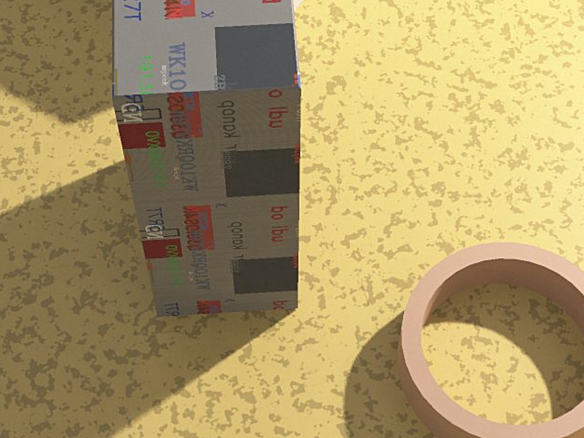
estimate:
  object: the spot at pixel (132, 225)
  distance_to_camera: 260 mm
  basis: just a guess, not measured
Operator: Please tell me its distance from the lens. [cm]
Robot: 58.3 cm
